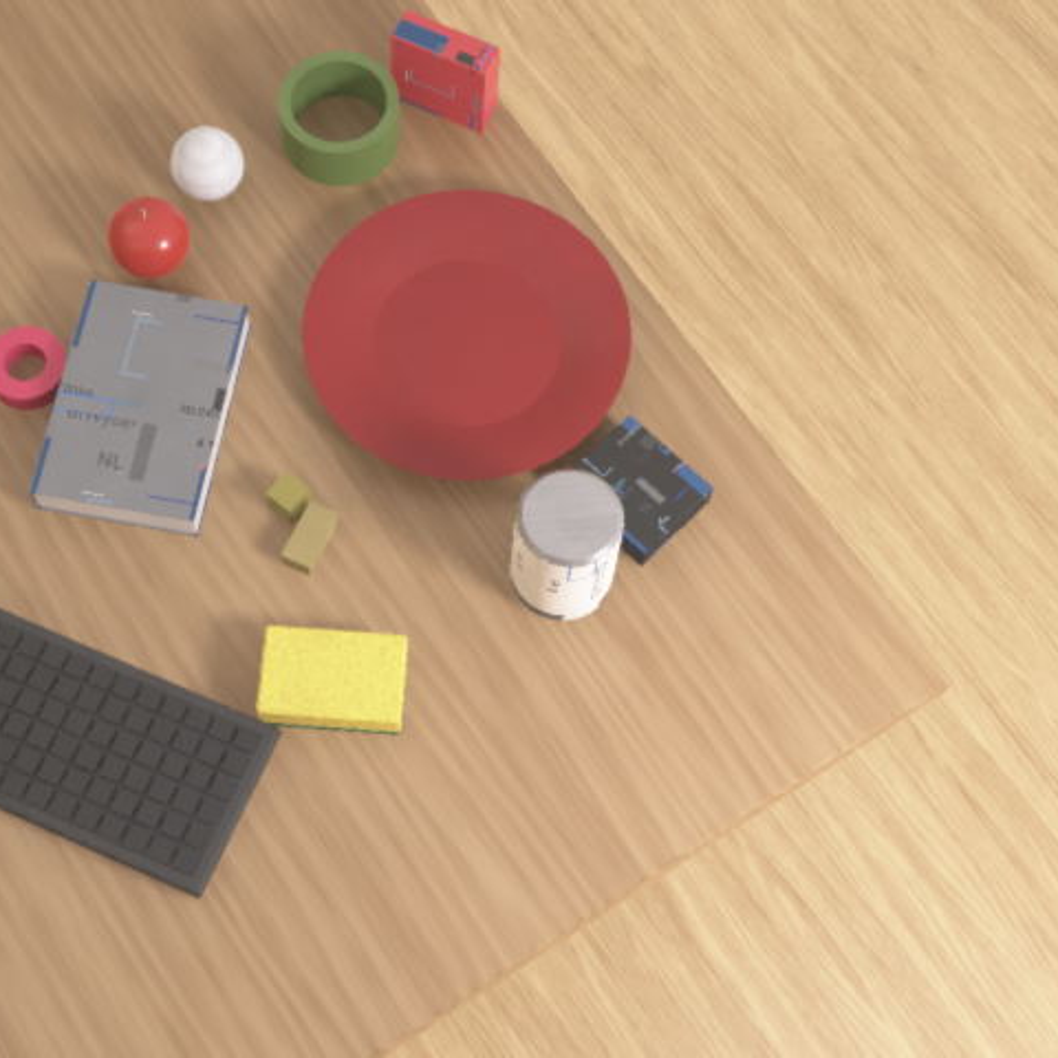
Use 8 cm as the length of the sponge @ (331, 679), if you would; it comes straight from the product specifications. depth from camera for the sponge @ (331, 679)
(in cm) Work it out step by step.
Real span = 8.0 cm, as given
Endpoints: (261, 674), (404, 685)
Span in pixels = sqrt((404 - 261)^2 + (685 - 674)^2) = 143 px
Focal length: about 2130 px
Depth = focal length * real span / span in pixels = 2130 * 8.0 / 143 = 119.2 cm
